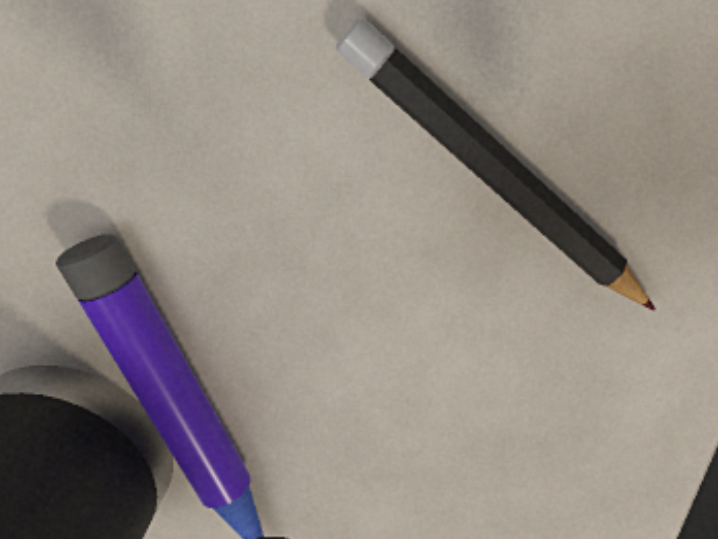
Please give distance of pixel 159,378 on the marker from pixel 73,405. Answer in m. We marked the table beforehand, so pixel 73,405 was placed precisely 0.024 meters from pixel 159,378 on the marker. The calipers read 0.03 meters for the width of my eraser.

0.024

